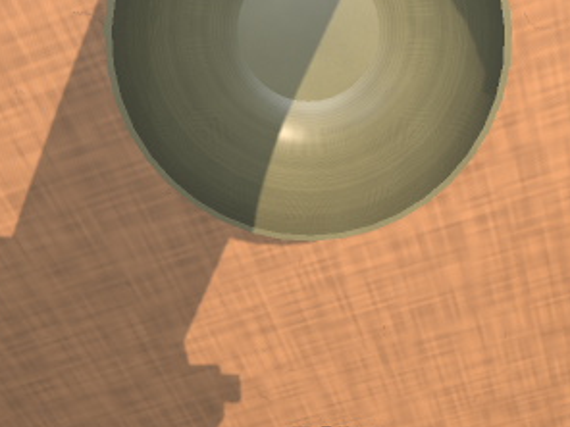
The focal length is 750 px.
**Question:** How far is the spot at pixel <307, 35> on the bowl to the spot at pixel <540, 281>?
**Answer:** 196 mm

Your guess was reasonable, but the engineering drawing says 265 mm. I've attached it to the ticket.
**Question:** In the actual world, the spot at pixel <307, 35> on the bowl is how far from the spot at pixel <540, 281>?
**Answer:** 265 mm

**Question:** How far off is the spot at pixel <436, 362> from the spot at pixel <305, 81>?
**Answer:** 264 mm

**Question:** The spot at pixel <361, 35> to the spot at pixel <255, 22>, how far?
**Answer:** 68 mm

